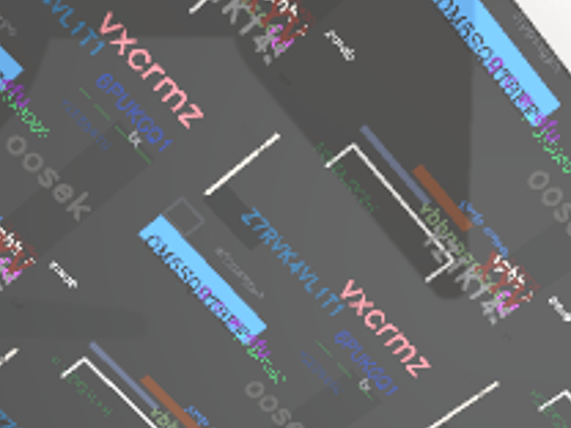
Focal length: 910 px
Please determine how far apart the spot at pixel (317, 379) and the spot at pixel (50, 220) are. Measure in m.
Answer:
0.058
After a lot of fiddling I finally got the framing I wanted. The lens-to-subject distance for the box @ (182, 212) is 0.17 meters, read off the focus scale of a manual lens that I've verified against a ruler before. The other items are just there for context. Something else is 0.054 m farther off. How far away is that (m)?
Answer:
0.224
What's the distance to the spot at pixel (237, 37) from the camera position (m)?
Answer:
0.159
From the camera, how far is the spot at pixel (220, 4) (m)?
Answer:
0.157
